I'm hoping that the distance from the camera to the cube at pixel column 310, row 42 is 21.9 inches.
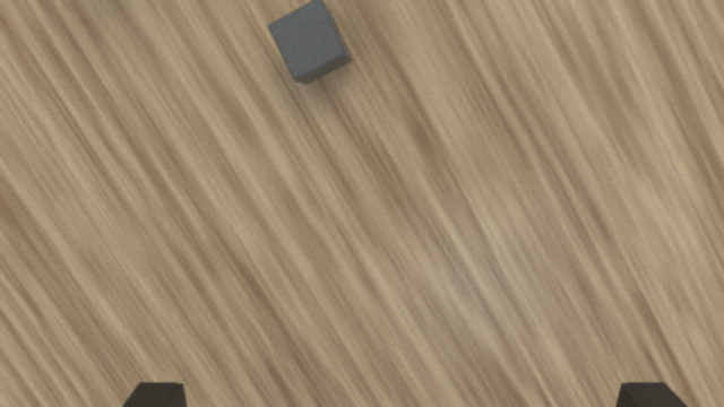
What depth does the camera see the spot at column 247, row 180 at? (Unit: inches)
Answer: 9 inches
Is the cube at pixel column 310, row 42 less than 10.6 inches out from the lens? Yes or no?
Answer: Yes
